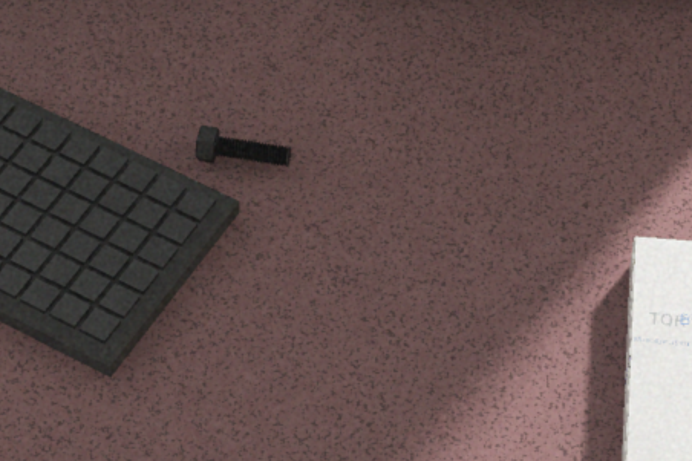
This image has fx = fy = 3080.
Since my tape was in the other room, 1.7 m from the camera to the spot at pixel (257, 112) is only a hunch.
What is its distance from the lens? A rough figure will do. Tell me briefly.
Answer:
Looks like 1.8 m.
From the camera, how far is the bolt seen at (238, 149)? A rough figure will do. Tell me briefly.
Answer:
Maybe 1.7 m.
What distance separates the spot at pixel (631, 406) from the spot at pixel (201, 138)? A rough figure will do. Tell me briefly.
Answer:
approx 0.3 m
